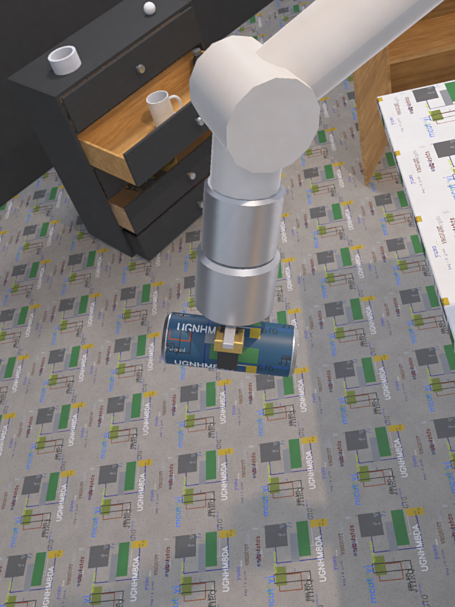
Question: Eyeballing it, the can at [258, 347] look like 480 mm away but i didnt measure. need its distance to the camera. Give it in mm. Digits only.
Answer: 651

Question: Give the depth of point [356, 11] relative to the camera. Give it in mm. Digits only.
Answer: 484

